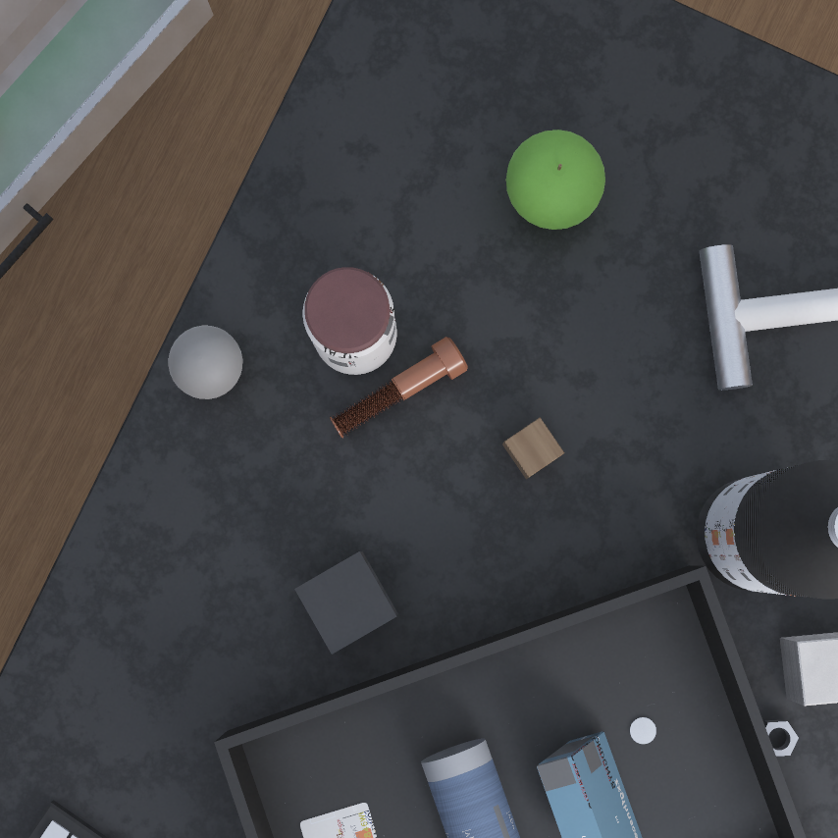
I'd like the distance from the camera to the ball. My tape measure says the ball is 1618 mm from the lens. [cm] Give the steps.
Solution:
Distance ≈ 161.8 cm (given)
There's nothing to calculate: the depth is 161.8 cm.
